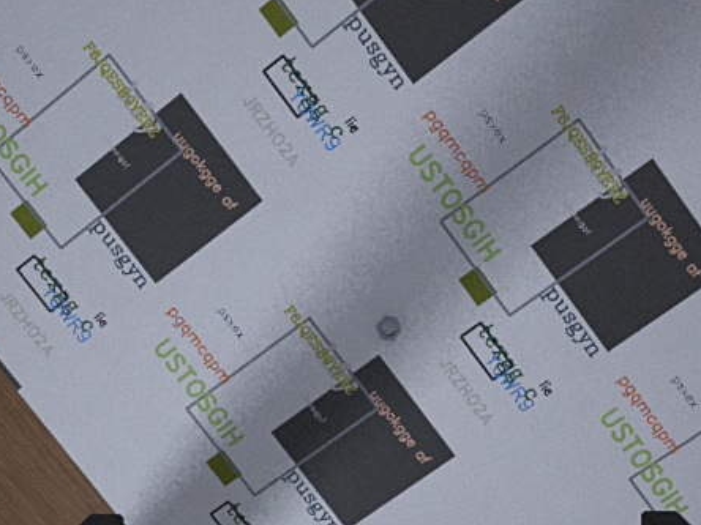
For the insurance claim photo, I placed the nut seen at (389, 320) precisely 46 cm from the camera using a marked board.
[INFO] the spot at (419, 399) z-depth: 47.2 cm.
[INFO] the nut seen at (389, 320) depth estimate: 46 cm.
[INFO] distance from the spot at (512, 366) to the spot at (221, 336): 20.7 cm.
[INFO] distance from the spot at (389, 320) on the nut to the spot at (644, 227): 18.4 cm.
